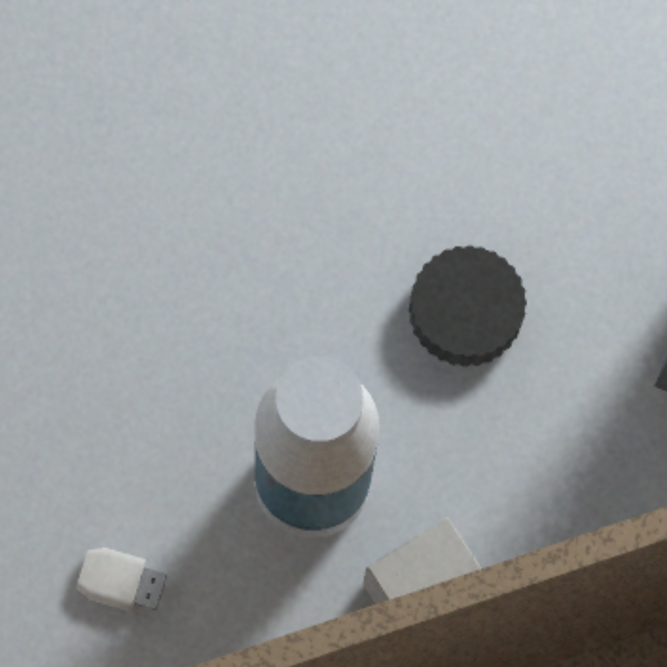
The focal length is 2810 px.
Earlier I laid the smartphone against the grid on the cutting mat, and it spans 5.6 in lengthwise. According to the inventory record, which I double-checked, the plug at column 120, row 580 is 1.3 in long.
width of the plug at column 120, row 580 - 0.8 in.
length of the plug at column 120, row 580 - 1.3 in.
